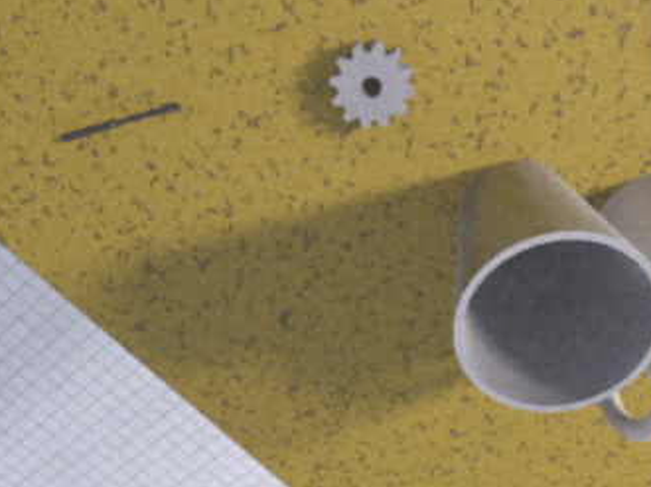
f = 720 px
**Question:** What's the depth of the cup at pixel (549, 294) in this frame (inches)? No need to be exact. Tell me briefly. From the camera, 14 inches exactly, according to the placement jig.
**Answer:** That's 14 inches.

